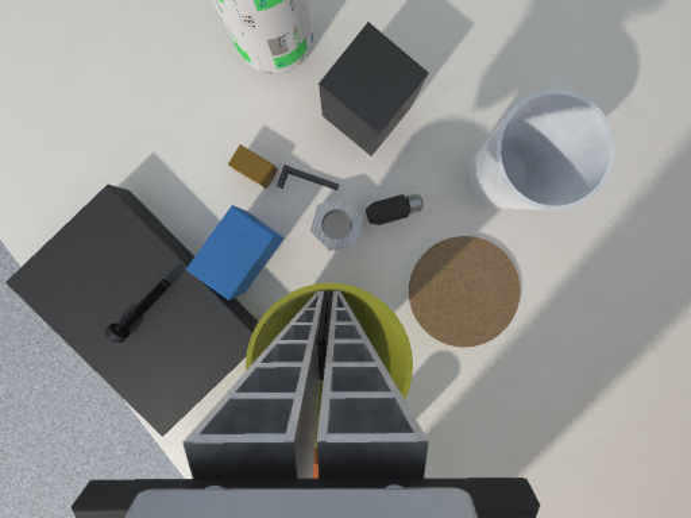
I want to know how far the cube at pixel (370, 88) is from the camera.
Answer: 22.2 centimetres
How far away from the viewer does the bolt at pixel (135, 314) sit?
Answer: 23.8 centimetres
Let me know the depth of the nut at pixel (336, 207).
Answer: 25.7 centimetres
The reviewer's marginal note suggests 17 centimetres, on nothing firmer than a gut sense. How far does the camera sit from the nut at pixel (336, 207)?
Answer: 25.7 centimetres
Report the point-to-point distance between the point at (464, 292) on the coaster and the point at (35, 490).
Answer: 151.2 centimetres
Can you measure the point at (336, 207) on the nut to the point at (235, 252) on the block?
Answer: 8.5 centimetres
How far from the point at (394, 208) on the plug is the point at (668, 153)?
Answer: 25.1 centimetres
